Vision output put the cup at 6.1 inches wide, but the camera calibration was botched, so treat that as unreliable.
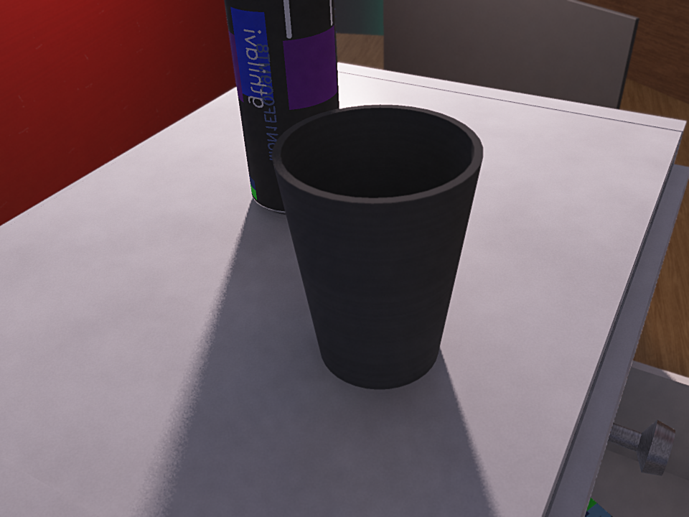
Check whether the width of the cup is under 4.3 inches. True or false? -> true
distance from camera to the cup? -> 8.4 inches
